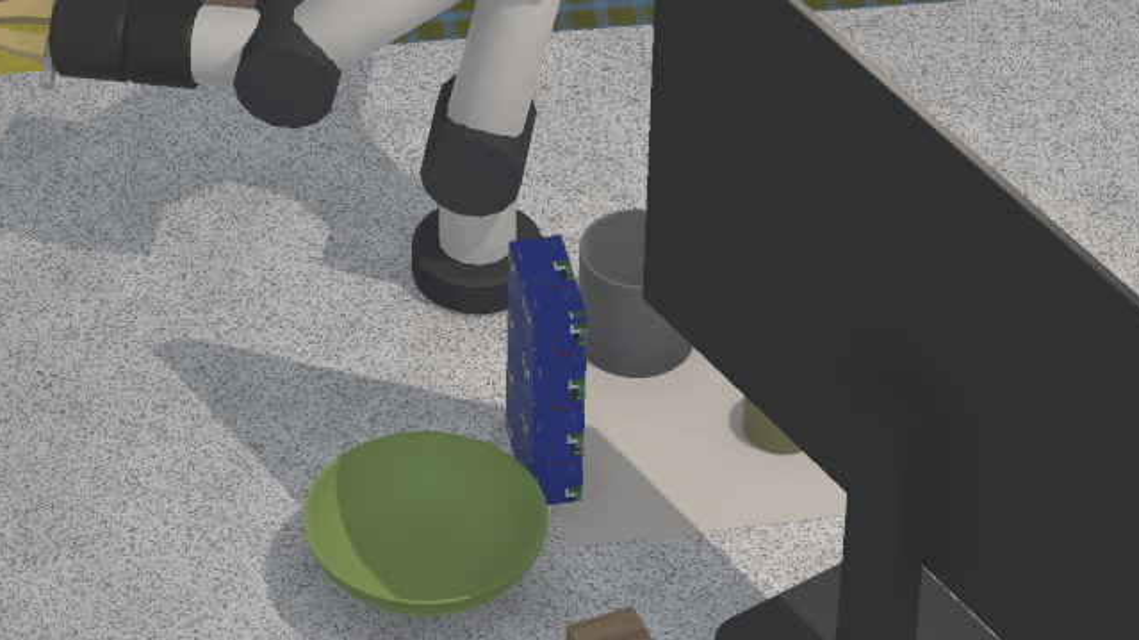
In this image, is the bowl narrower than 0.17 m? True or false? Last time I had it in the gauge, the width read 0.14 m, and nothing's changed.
true

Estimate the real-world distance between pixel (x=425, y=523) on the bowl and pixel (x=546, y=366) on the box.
0.13 m

